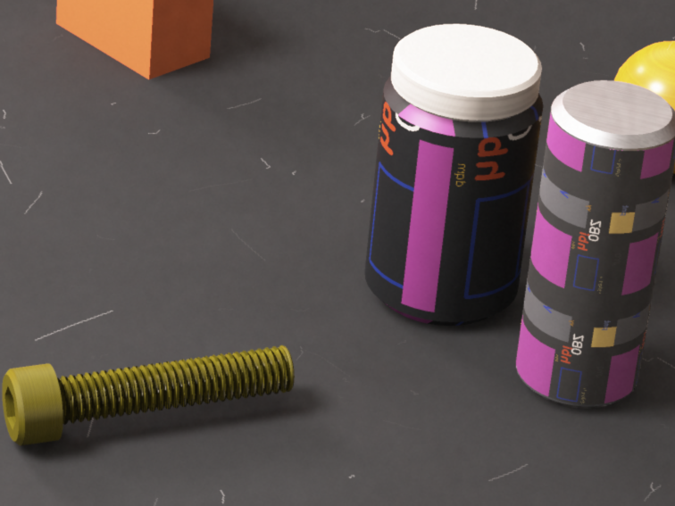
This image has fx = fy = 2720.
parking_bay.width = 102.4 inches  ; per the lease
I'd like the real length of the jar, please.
5.1 inches
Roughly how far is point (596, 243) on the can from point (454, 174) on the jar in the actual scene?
3.1 inches
